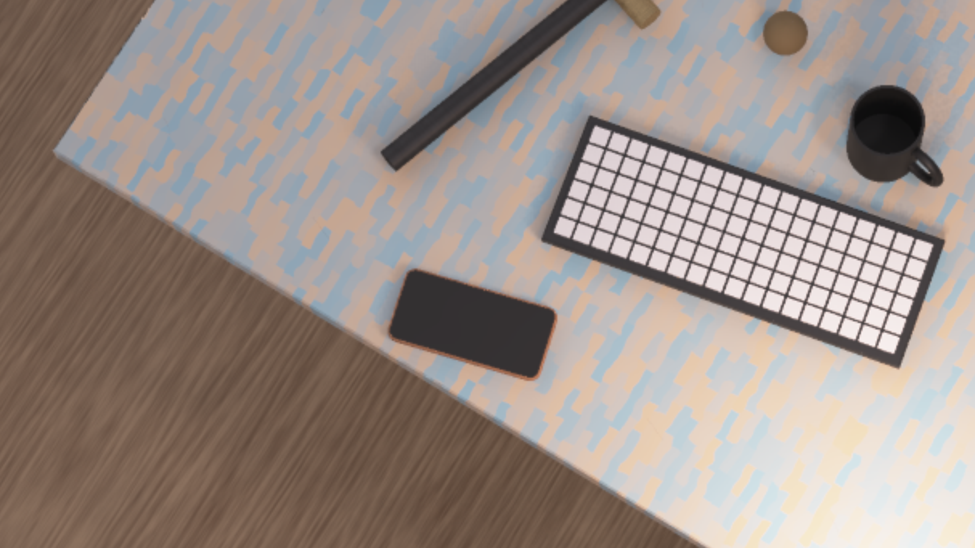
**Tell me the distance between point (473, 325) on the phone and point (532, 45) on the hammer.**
0.28 meters

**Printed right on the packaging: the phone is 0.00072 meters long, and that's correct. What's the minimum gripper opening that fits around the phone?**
0.07 meters

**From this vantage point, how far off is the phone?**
3.38 meters

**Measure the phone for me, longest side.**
It looks closer to 0.15 meters, so I'd double-check that 0.00072 meters.

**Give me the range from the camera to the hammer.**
3.43 meters

